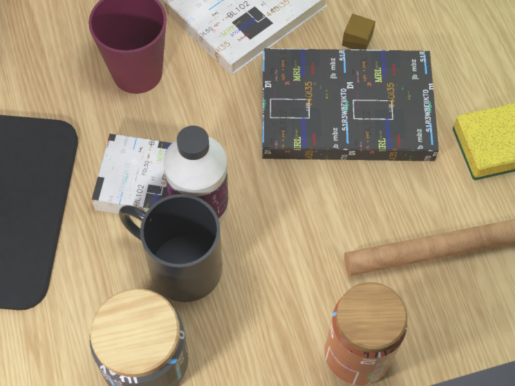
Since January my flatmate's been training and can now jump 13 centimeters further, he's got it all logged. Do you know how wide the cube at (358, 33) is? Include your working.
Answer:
Depth ≈ 103.7 cm
Opposite edges: (345, 29), (371, 37)
Size in pixels = √((371 − 345)² + (37 − 29)²) = 27 px
Focal length ≈ 910 px
Real size = depth × size in pixels / focal length = 103.7 × 27 / 910 = 3.1 cm
